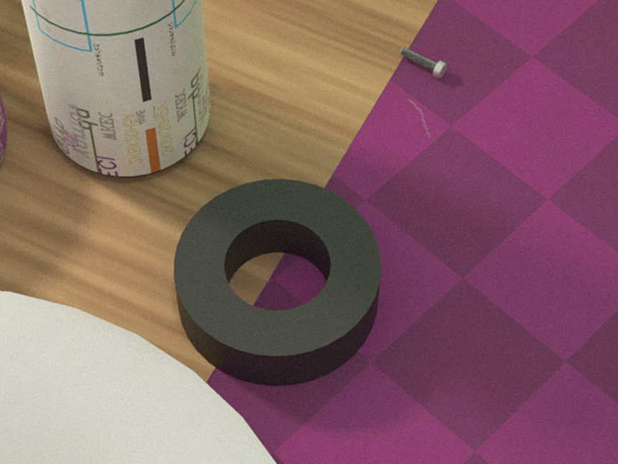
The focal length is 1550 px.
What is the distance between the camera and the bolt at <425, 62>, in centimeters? 52.7 cm.
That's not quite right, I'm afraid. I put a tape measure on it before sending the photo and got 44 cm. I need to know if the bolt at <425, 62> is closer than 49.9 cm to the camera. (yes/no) Yes.
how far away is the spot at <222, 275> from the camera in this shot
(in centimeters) 38.7 cm.
